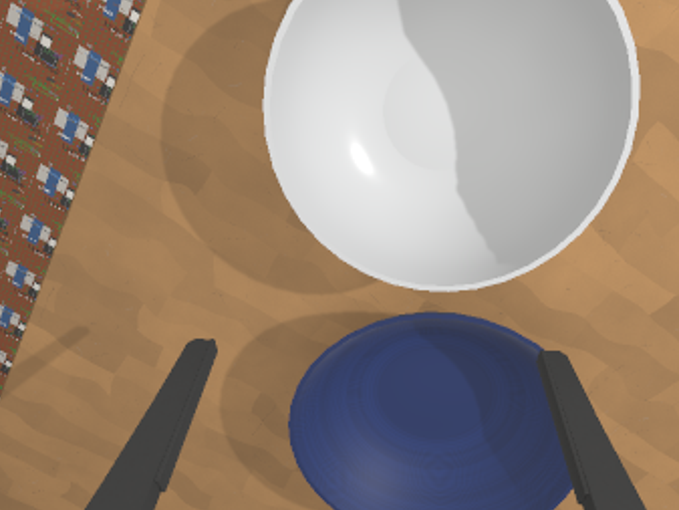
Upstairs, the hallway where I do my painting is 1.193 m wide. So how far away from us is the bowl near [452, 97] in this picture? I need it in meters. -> The camera is separated from the bowl near [452, 97] by 0.245 m.
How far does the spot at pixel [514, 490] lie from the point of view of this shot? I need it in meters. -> The distance from the camera to the spot at pixel [514, 490] is 0.309 m.
